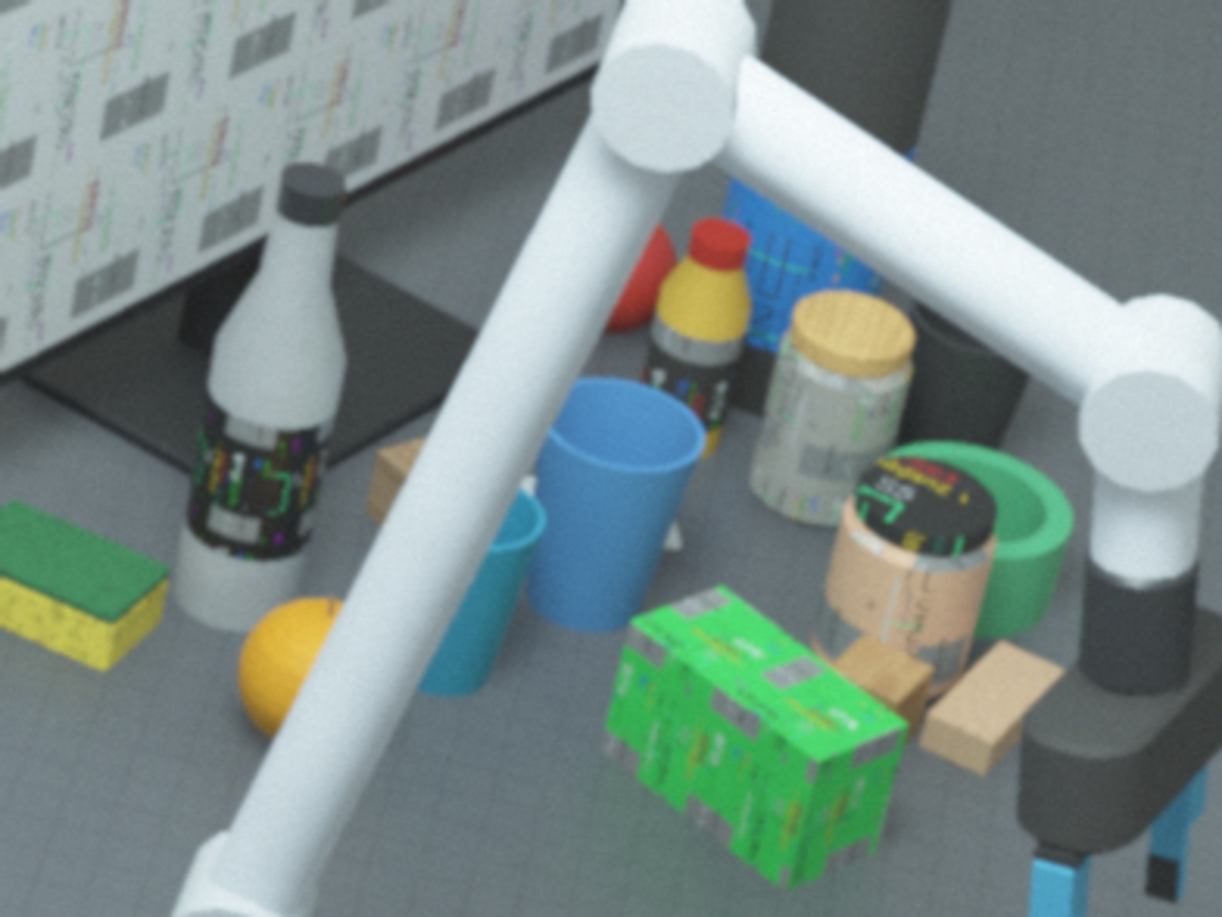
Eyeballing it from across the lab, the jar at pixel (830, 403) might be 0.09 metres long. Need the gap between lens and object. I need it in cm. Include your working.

True size ≈ 11.8 cm
Opposite edges: (804, 525), (861, 295)
Size in pixels = √((861 − 804)² + (525 − 295)²) = 237 px
Focal length ≈ 6080 px
Depth = focal length × true size / size in pixels = 6080 × 11.8 / 237 = 302.7 cm
